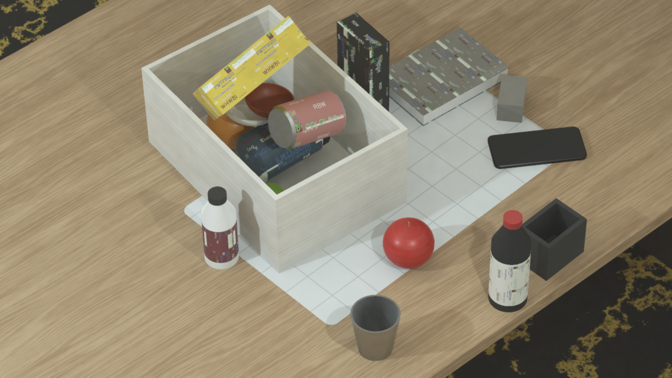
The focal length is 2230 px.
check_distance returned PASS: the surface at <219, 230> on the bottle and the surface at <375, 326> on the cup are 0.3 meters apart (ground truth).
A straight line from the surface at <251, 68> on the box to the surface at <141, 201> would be 0.3 meters long.
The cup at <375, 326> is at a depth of 3.6 meters.
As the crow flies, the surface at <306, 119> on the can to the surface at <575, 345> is 1.2 meters.
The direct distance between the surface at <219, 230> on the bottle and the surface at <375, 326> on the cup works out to 0.3 meters.
